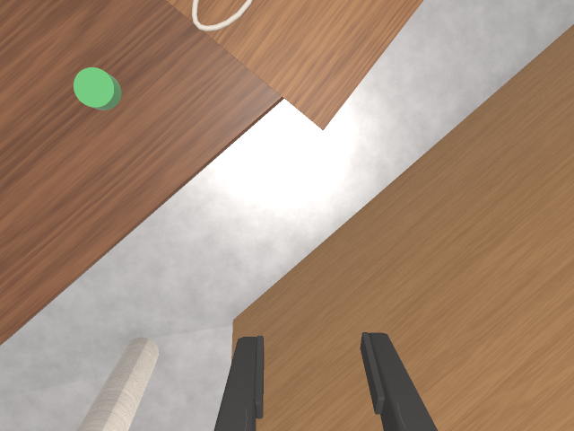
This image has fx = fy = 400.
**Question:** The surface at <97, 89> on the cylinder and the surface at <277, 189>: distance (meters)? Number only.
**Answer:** 0.751

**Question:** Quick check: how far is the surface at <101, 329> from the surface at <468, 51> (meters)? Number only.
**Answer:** 1.24

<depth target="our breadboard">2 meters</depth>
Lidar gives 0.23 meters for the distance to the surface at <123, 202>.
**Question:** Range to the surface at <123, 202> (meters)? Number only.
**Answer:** 0.23

